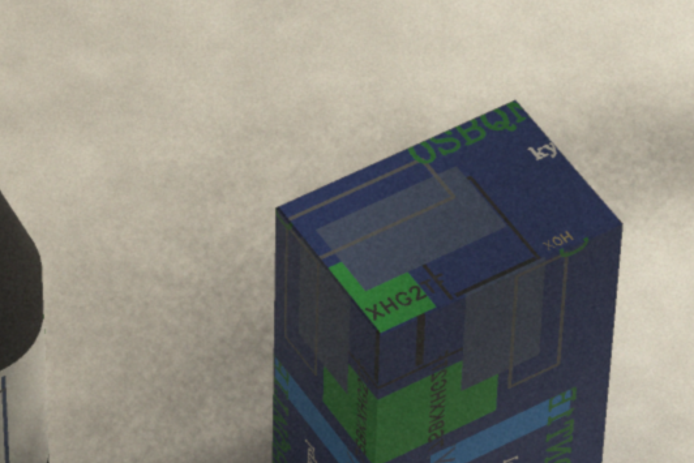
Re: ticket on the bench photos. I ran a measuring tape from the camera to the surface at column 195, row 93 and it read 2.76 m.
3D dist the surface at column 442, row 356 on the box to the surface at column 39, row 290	0.19 m
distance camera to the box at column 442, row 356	2.41 m
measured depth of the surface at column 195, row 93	2.76 m
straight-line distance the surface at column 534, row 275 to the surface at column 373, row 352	0.08 m
